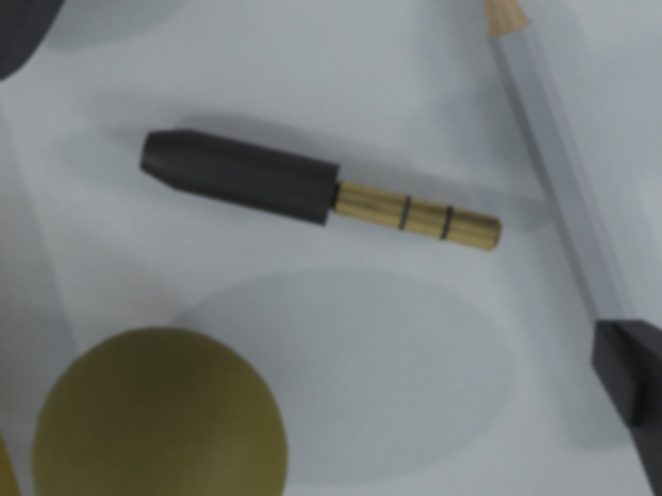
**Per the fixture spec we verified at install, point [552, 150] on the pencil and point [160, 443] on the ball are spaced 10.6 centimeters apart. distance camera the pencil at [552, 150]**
25.2 centimeters

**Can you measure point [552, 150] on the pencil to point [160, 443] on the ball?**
10.6 centimeters

